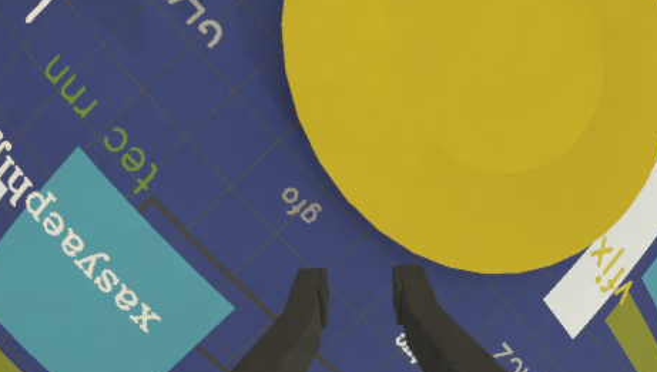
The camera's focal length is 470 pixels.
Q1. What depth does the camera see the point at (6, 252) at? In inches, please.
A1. Depth: 7.8 inches.

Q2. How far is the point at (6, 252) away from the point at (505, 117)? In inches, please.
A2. Roughly 10.5 inches.

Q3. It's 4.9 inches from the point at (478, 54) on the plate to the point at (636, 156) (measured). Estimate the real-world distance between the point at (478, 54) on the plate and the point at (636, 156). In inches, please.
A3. Using the given value, 4.9 inches.

